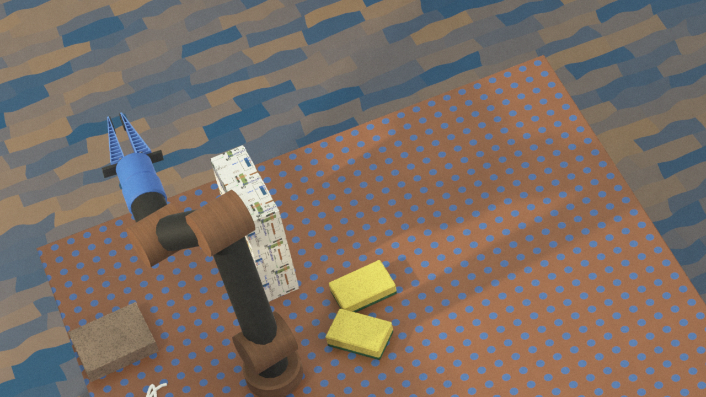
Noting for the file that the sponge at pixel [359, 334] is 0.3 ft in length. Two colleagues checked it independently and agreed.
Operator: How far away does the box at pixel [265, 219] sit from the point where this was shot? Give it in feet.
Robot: 9.4 ft.
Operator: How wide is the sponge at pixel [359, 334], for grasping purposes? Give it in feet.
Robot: 0.2 ft.
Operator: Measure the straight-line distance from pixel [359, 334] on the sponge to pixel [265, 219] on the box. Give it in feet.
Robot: 0.7 ft.
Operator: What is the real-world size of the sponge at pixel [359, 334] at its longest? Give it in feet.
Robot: 0.3 ft.
